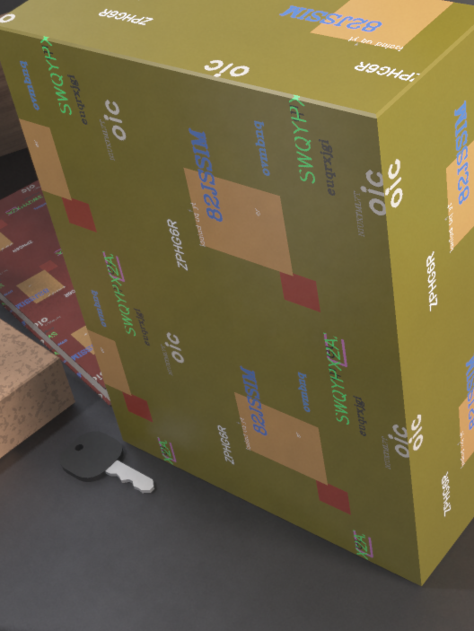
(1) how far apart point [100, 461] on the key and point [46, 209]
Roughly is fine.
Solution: 20 centimetres
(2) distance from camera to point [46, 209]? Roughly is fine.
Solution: 67 centimetres
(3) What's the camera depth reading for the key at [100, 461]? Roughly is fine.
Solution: 52 centimetres
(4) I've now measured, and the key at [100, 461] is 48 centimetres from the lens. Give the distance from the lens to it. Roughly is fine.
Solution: 48 centimetres
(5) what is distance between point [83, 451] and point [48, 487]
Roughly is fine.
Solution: 2 centimetres
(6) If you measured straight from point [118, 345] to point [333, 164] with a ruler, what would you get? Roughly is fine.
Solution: 16 centimetres
